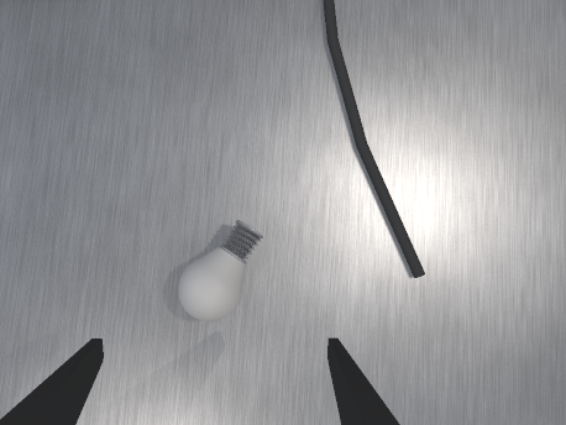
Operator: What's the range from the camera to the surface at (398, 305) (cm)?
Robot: 19
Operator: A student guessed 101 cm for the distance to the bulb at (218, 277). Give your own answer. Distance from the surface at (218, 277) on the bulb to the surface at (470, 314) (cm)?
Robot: 10
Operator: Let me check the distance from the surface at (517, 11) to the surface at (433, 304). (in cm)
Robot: 13
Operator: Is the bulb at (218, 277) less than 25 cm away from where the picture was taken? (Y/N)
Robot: Y
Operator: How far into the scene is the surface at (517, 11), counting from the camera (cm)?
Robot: 21
